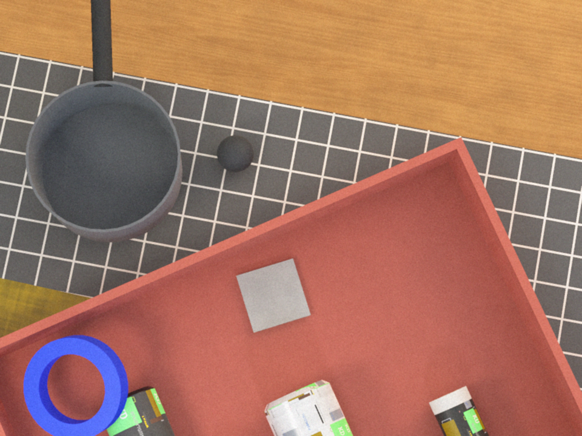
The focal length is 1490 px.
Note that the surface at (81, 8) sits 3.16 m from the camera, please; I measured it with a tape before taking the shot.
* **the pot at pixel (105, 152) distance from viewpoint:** 2.15 m
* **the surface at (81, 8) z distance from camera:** 3.16 m
